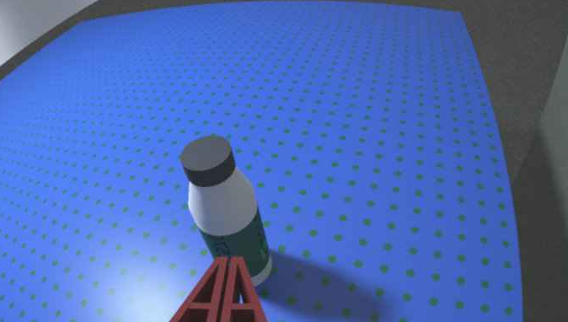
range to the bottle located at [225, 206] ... 20.1 cm
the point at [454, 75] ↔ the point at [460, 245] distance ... 29.6 cm
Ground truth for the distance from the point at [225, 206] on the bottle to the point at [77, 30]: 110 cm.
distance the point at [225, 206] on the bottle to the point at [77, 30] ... 110 cm
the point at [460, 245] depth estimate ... 28.7 cm
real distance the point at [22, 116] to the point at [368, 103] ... 66.7 cm
